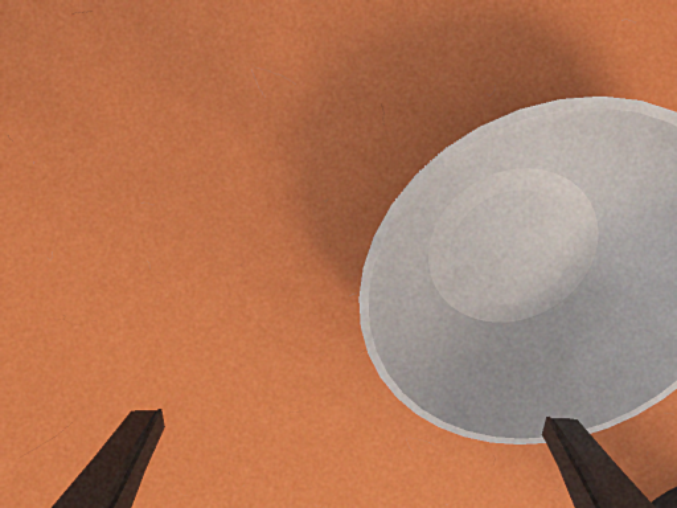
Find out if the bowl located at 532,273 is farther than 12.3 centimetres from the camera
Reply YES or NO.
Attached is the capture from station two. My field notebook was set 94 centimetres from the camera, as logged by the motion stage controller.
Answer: YES
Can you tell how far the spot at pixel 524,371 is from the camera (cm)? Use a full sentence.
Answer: Relative to the camera, the spot at pixel 524,371 sits at a depth of 19.7 centimetres.
